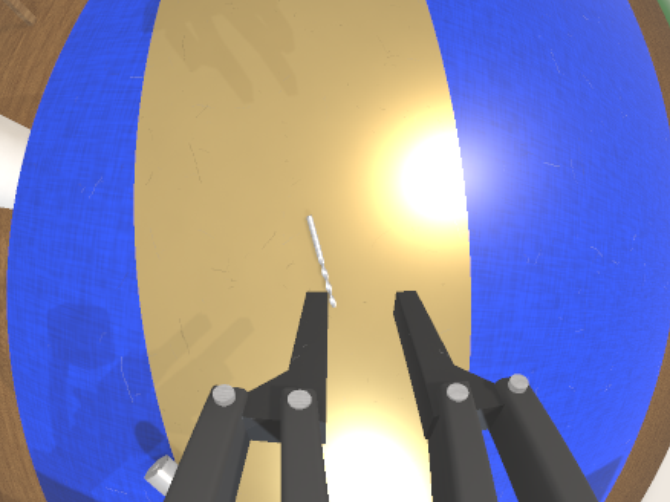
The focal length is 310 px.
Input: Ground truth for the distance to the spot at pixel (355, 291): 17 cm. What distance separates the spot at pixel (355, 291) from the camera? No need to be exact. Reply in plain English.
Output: From what you told me, 17 cm.
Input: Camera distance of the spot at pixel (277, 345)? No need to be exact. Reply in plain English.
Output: The depth is 16 cm.
